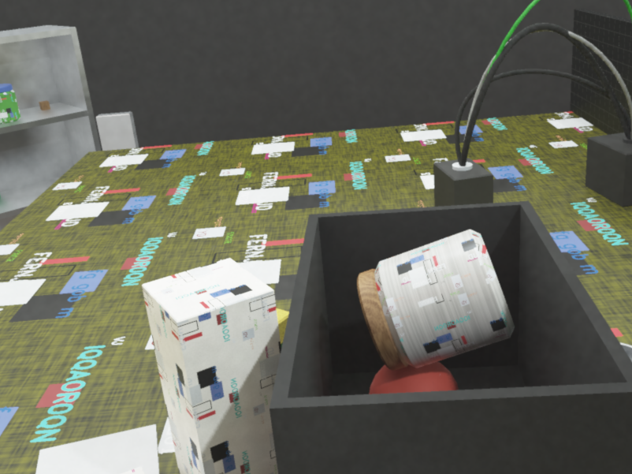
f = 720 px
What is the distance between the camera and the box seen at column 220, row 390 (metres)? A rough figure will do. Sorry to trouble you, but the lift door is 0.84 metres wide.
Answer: ~0.49 metres.
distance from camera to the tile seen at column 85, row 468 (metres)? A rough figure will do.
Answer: ~0.61 metres.
